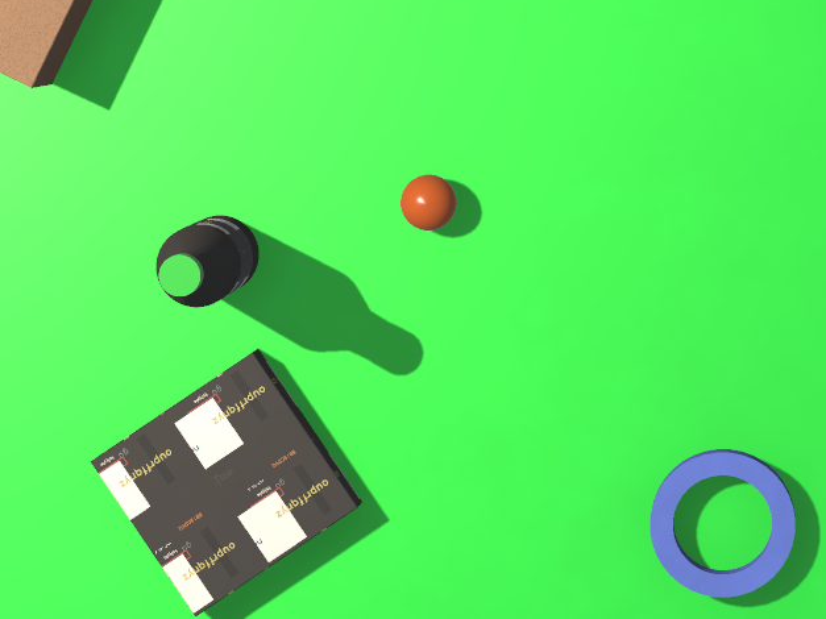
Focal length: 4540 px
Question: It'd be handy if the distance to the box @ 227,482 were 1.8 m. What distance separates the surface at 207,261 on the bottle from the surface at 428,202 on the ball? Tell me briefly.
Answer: 0.21 m

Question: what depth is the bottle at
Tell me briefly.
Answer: Roughly 3.31 m.

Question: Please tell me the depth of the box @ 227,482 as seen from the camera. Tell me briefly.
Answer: Depth: 3.46 m.

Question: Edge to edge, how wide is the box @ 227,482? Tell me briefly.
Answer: Looks like 0.15 m.

